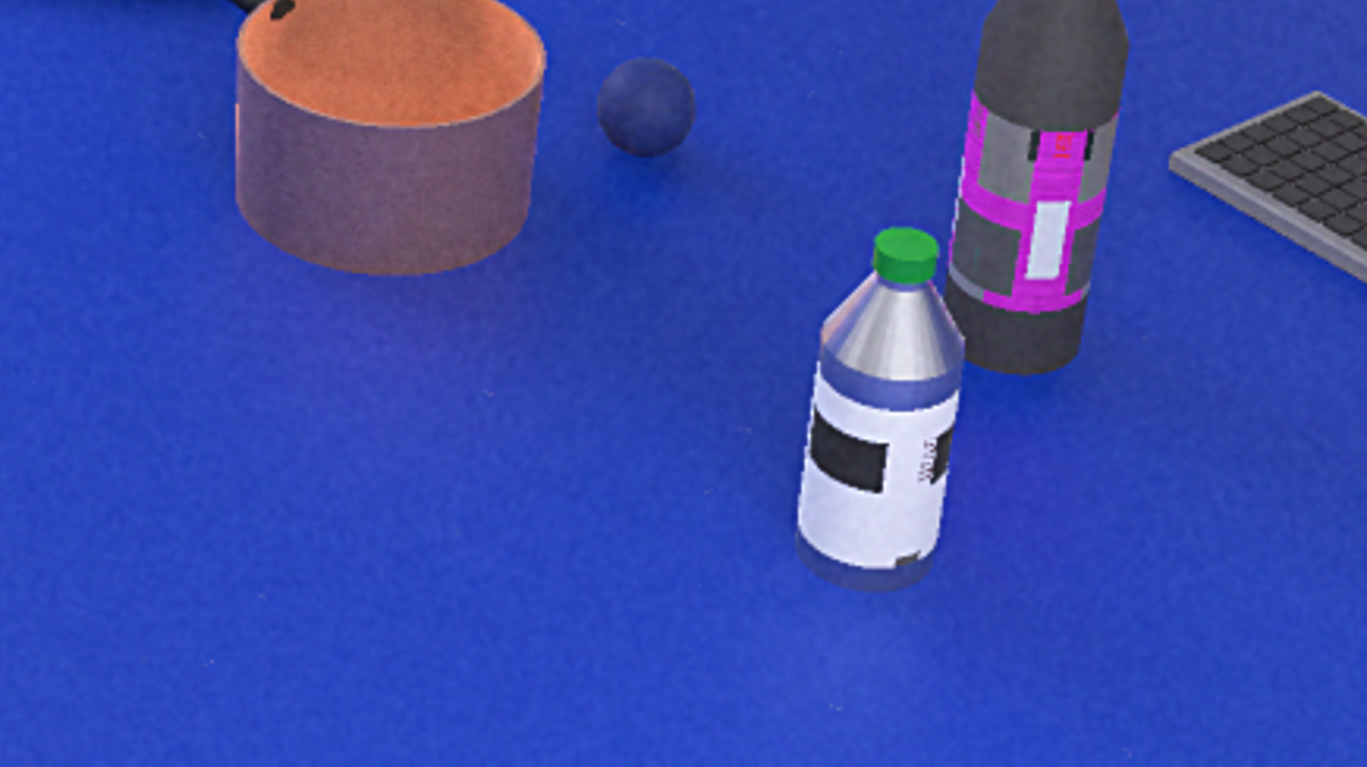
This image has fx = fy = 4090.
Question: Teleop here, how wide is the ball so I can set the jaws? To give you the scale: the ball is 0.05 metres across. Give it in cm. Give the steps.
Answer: Actual size = 5.0 cm (from the question)
Answer: 5.0 cm
